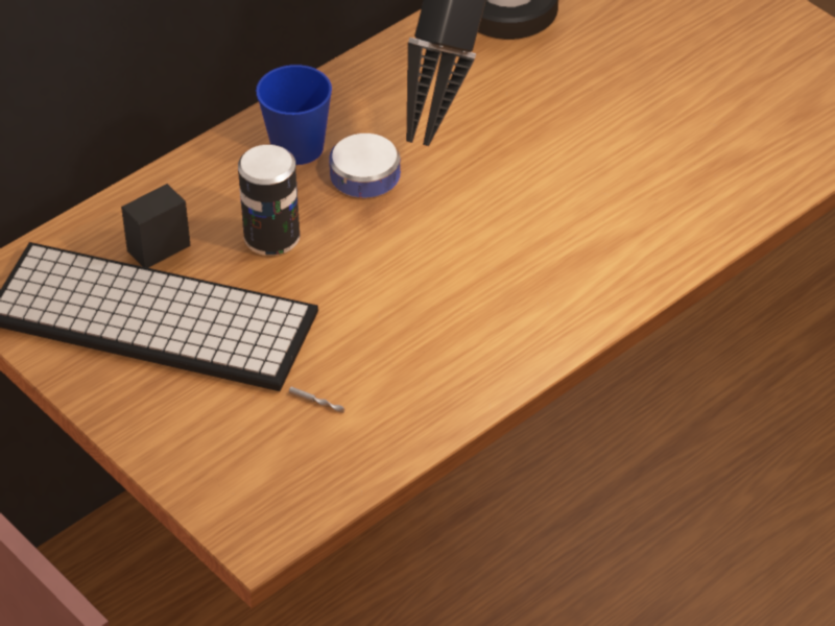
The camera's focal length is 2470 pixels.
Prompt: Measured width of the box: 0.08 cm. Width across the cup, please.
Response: approx. 0.08 m

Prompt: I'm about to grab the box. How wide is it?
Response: I think there's been a mix-up: it looks like 0.08 m, not 0.08 cm.

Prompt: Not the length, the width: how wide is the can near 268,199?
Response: approx. 0.06 m

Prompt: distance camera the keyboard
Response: approx. 2.8 m

